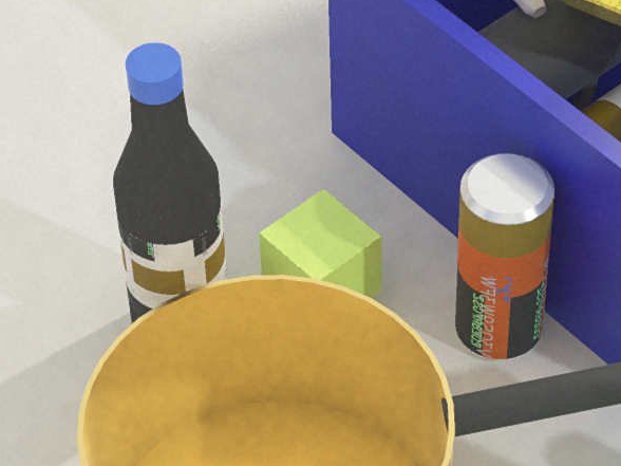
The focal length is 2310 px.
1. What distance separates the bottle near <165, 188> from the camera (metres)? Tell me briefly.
1.28 meters from the camera.
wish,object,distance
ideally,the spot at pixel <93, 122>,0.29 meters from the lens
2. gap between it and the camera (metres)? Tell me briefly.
1.52 meters or so.
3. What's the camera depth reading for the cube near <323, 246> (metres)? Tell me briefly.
Around 1.38 meters.
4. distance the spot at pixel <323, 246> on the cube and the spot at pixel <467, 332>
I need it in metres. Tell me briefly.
About 0.1 meters, straight-line.
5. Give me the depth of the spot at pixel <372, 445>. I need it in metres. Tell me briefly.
About 1.35 meters.
